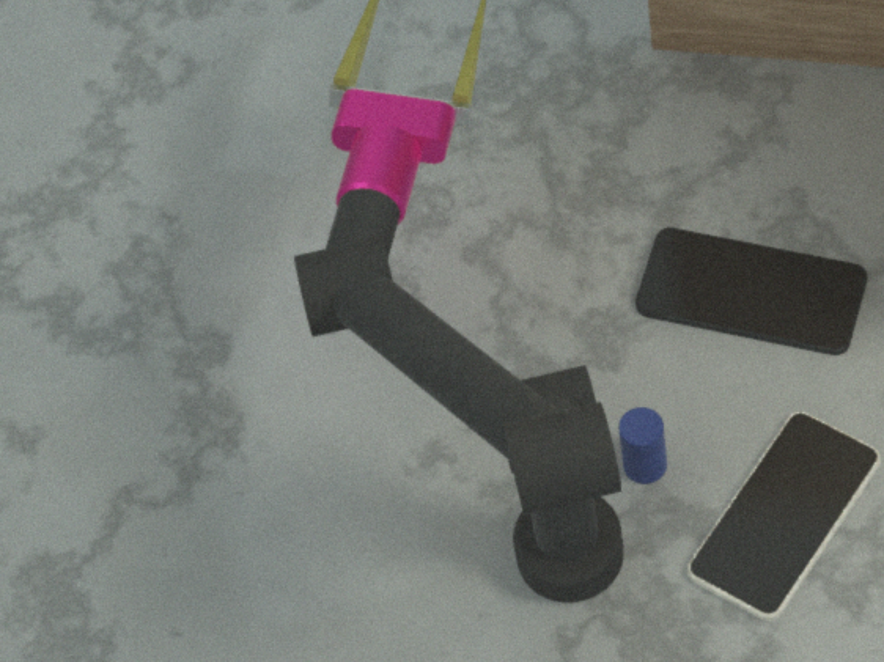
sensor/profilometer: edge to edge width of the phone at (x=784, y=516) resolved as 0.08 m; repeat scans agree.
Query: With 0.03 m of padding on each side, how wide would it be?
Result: Going by the figure you gave, it's 0.14 m.
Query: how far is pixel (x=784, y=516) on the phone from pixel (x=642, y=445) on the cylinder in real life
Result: The distance from pixel (x=642, y=445) on the cylinder to pixel (x=784, y=516) on the phone is 0.12 m.
